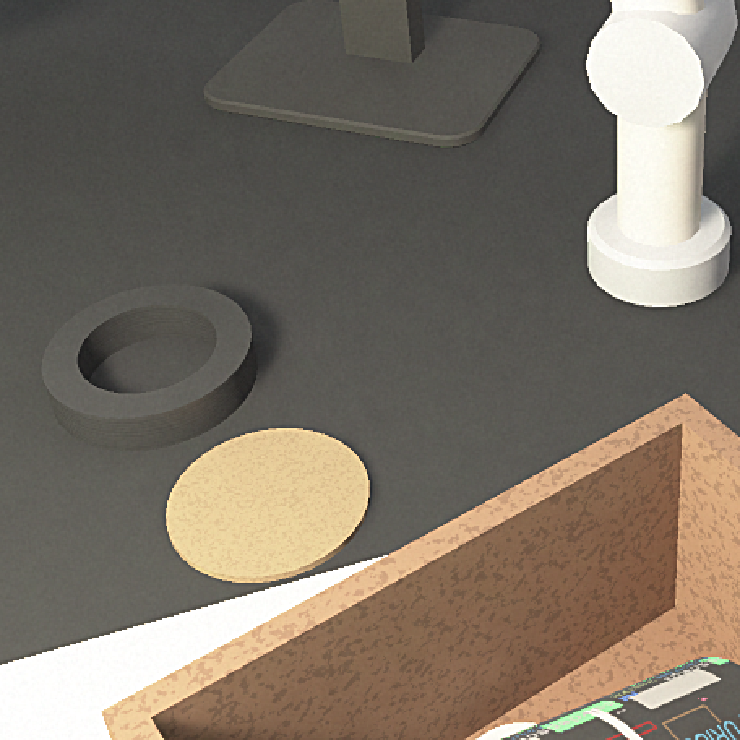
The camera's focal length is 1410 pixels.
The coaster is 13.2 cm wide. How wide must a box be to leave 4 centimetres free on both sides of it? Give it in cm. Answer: 21.2
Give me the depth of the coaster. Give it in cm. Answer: 93.8
